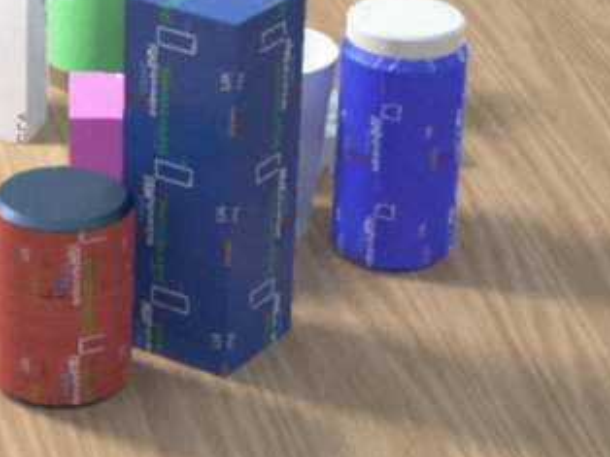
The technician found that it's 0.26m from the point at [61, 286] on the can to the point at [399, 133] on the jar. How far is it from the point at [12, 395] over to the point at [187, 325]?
0.11m
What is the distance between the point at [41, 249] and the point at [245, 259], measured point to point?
0.13m
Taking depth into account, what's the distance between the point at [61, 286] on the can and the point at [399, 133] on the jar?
0.26m
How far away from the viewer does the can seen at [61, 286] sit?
1.37m
